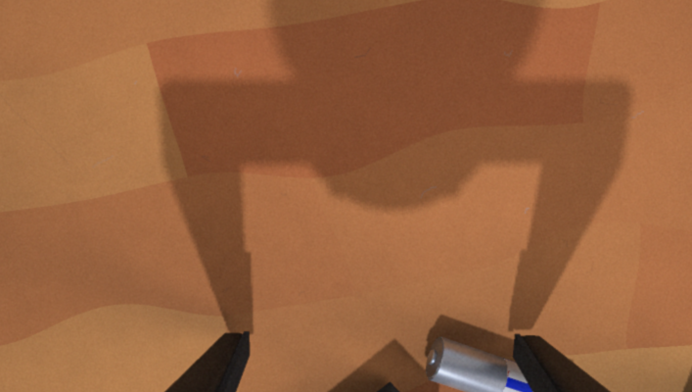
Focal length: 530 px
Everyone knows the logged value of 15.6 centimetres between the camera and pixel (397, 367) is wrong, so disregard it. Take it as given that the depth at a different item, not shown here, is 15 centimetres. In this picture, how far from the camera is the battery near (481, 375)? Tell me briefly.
In camera coordinates, the battery near (481, 375) has a depth of 16.5 centimetres.
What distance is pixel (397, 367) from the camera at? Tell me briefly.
The camera sees pixel (397, 367) at a depth of 18 centimetres.
